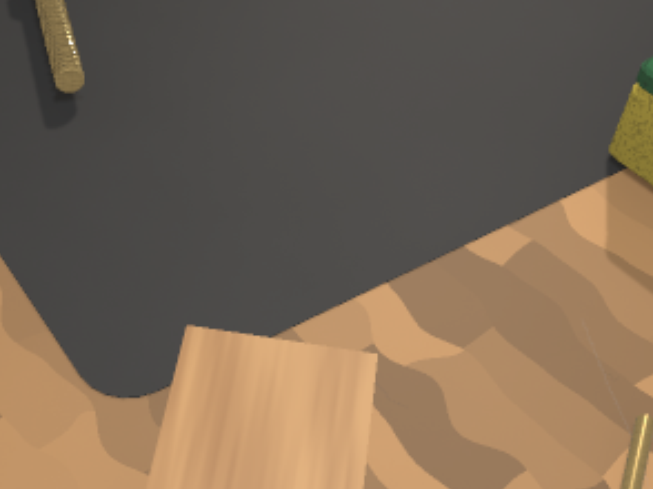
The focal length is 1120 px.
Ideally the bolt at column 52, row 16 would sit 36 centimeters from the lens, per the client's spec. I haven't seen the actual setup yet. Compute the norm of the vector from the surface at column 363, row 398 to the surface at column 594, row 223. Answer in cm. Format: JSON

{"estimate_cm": 12.1}

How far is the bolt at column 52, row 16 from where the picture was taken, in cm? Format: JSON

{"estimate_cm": 30.5}

